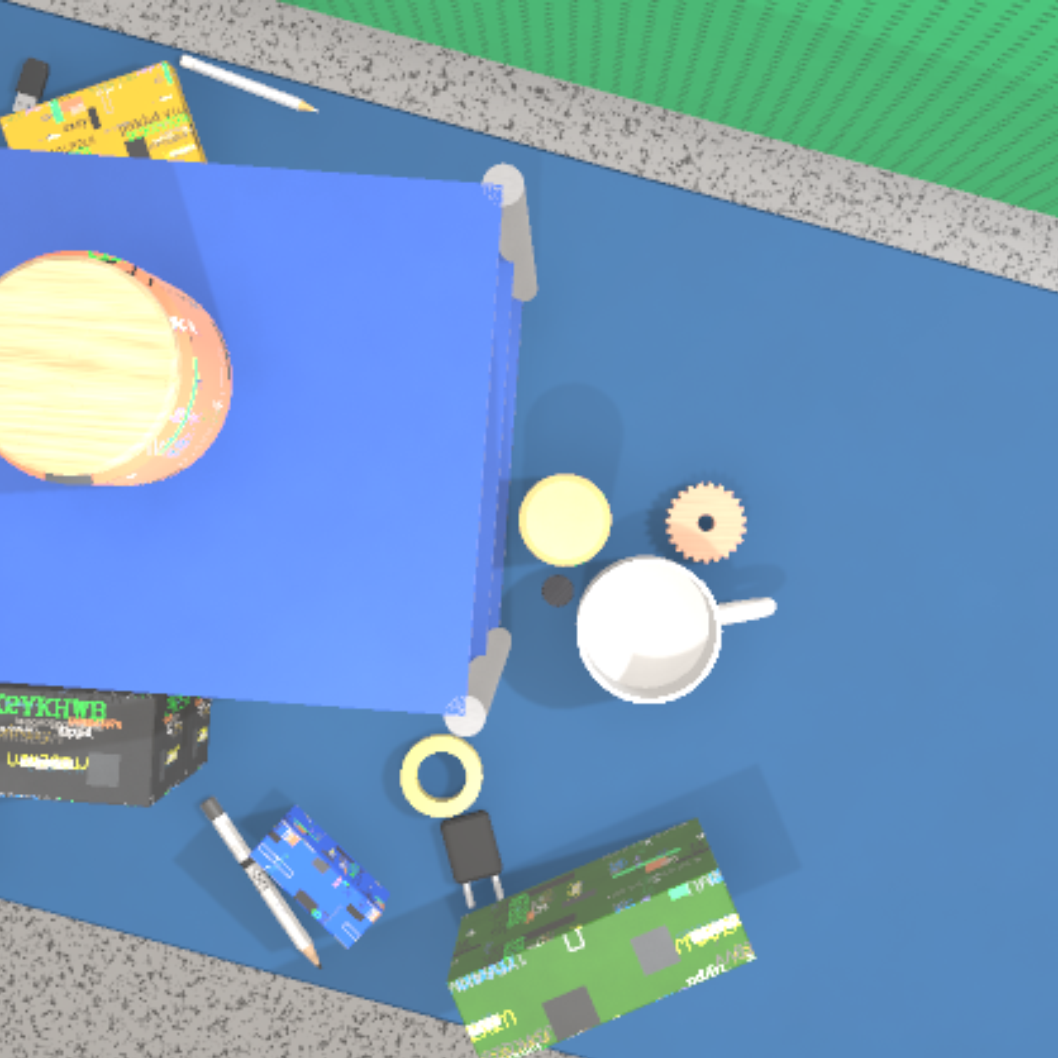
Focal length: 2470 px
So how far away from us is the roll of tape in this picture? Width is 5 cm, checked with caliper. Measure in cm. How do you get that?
Actual size ≈ 5.0 cm (given)
Opposite edges: (412, 804), (469, 747)
Apparent size = √((469 - 412)² + (804 - 747)²) = 81 px
Distance from the camera = focal length × actual size / apparent size = 2470 × 5.0 / 81 = 152.5 cm
